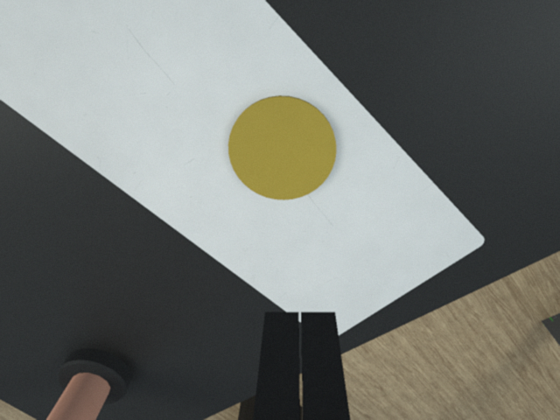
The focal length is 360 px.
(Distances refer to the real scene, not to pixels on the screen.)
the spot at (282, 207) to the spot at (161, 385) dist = 0.33 m
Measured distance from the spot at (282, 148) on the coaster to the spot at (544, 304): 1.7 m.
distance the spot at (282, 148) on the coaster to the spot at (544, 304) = 1.7 m
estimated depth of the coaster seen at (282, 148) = 0.31 m
